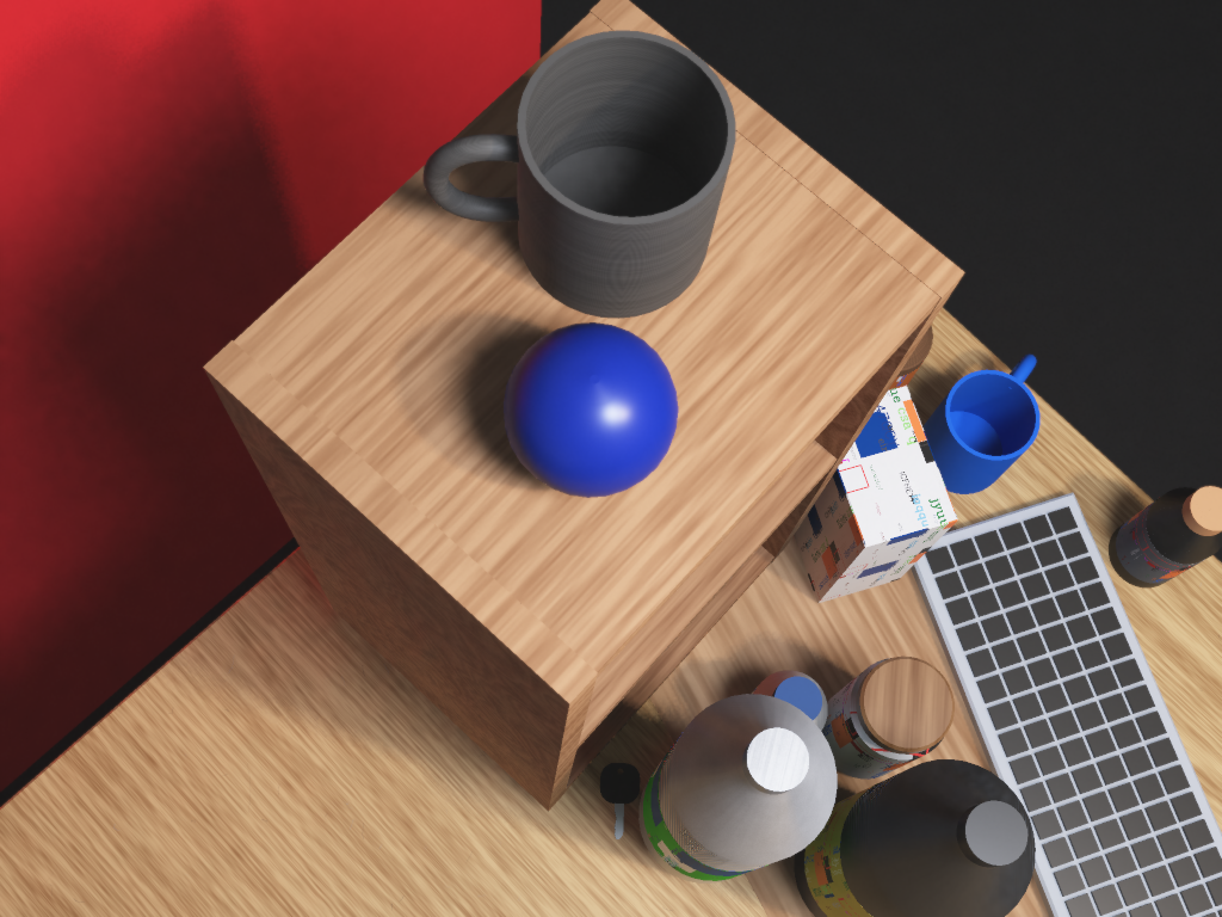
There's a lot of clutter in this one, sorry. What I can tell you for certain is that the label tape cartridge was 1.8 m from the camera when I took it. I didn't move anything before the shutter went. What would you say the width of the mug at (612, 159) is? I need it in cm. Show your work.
Distance ~ 58.7 cm
Edge pixels: (523, 95), (708, 242)
Size in pixels = sqrt((708 - 523)**2 + (242 - 95)**2) = 236 px
Focal length ~ 1540 px
Real size = distance * size in pixels / focal length = 58.7 * 236 / 1540 = 9.0 cm
